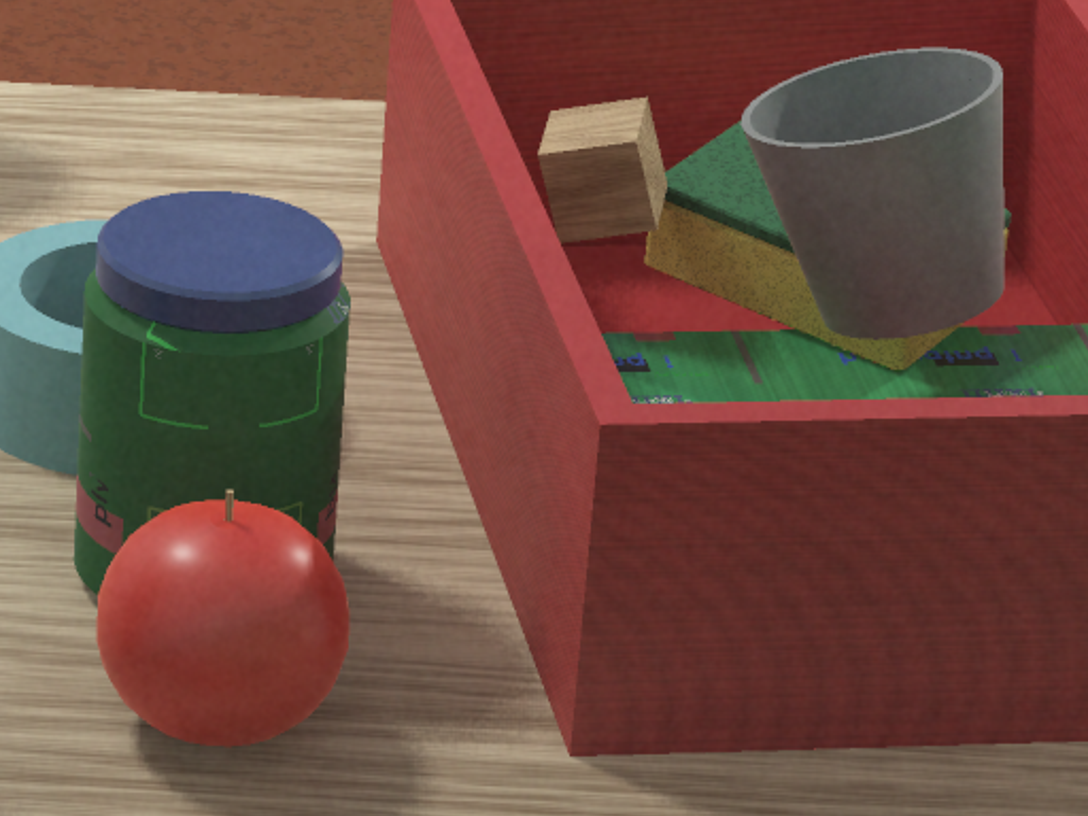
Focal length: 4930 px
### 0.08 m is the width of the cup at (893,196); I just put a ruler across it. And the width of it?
From what you told me, 0.08 m.

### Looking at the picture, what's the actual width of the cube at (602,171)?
0.04 m

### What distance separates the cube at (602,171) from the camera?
It's 1.81 m away.

